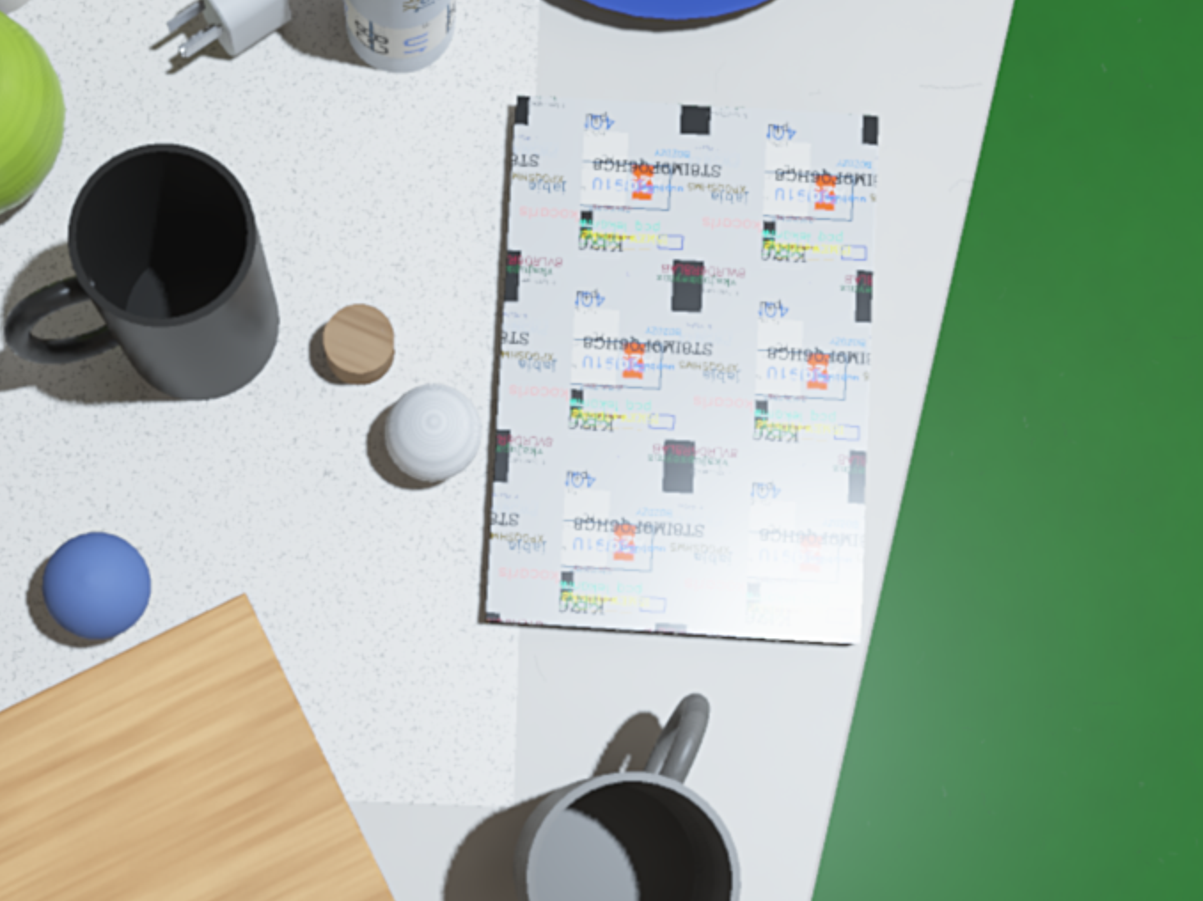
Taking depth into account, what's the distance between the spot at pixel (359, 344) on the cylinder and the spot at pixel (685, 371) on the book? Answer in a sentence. I'd say 0.133 metres.
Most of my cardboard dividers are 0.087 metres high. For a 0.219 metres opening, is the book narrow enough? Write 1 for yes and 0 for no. 1
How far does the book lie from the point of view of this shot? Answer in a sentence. I'd say 0.685 metres.
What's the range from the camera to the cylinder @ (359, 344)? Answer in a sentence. That's 0.677 metres.
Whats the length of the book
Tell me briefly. About 0.219 metres.
